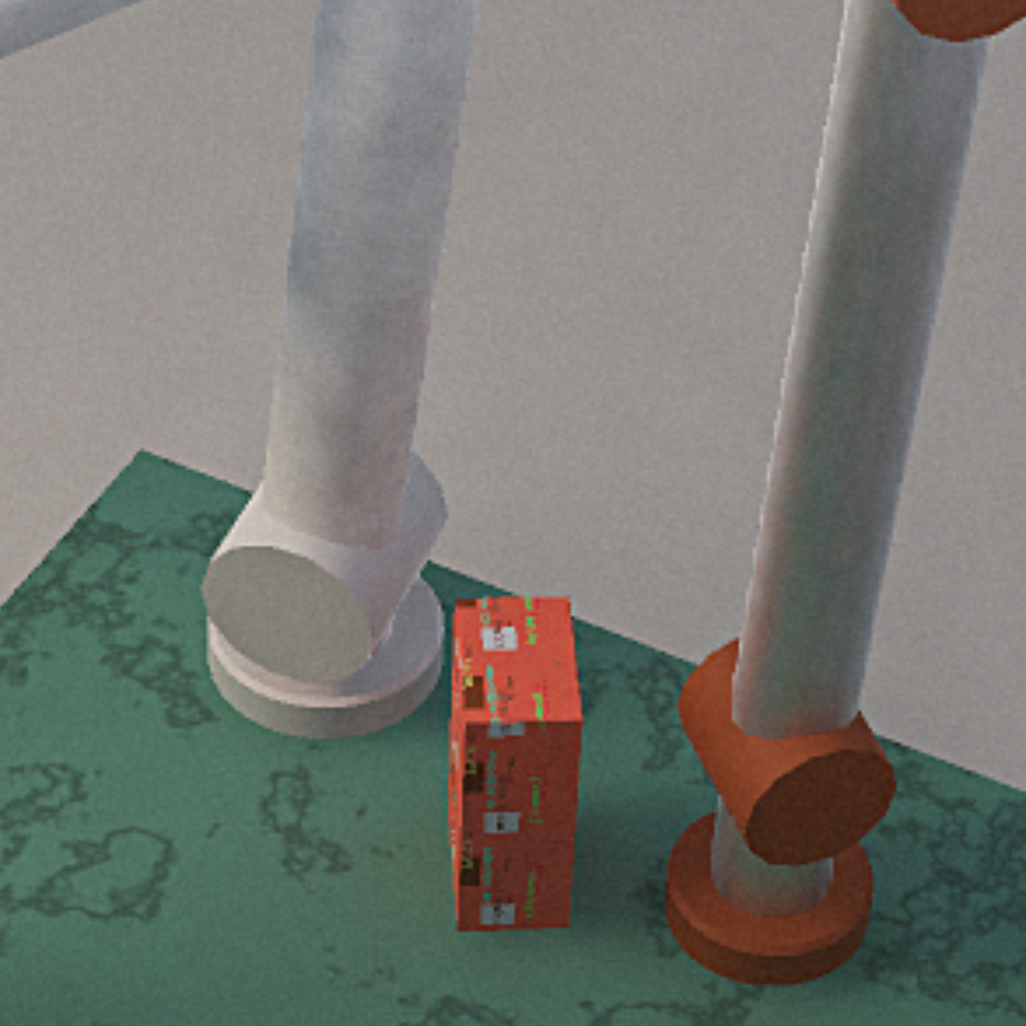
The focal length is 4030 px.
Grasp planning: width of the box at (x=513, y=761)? 0.07 metres
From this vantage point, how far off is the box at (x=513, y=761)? 2.22 metres
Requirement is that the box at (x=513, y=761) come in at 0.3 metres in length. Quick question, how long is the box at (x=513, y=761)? 0.2 metres
